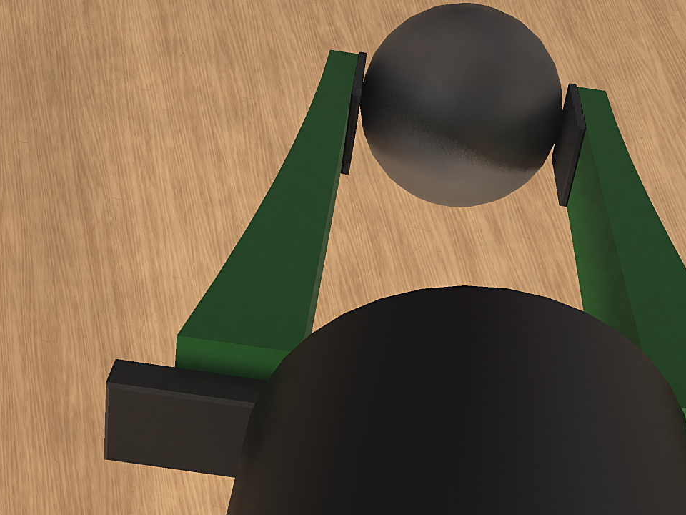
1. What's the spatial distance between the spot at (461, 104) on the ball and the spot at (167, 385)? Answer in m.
0.105m.
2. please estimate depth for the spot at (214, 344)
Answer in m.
0.155m.
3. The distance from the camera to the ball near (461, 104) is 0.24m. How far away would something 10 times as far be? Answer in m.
2.4m.
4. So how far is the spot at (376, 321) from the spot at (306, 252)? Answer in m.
0.042m.
